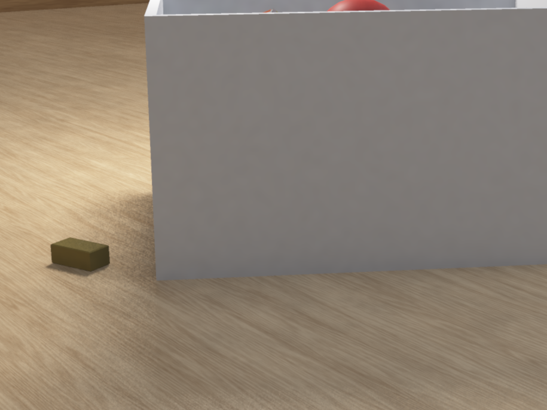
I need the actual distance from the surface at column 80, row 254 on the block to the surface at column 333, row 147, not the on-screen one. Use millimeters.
238 millimeters
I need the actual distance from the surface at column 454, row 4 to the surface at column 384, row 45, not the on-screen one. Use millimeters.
320 millimeters
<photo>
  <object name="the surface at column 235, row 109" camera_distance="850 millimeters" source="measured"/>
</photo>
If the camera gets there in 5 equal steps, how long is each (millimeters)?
170 millimeters
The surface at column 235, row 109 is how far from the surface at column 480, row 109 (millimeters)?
204 millimeters
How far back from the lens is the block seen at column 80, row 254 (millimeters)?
908 millimeters
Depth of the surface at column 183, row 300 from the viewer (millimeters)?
837 millimeters
